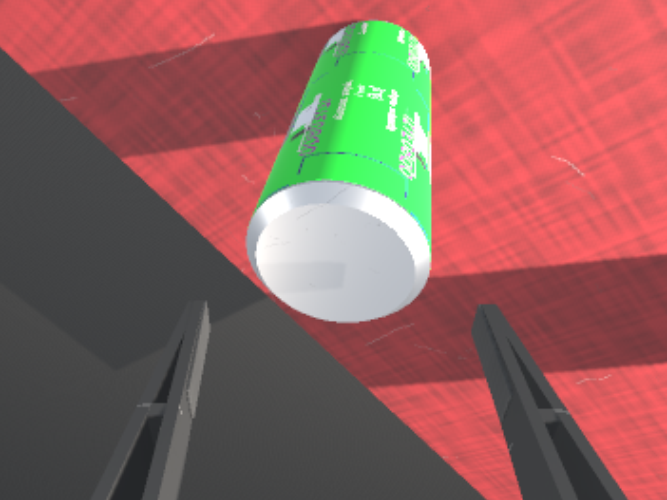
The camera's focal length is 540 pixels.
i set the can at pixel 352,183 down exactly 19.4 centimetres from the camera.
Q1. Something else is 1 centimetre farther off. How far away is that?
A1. 20.4 centimetres

